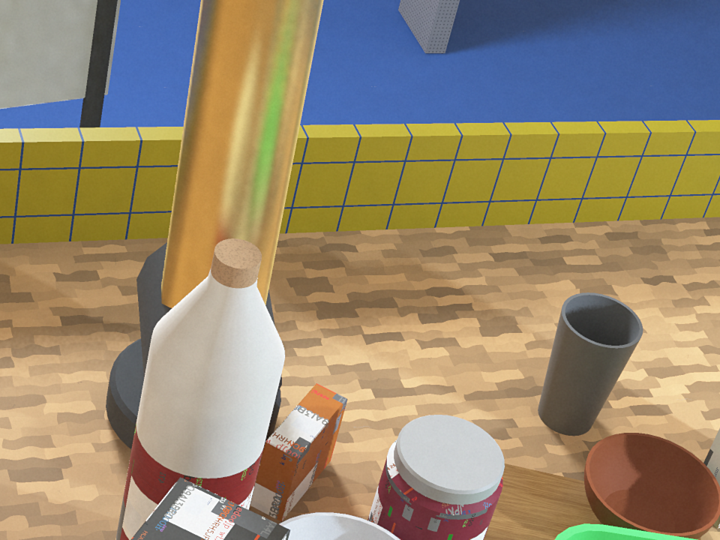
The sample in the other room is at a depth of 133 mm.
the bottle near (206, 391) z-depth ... 1076 mm
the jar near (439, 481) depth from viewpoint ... 1236 mm
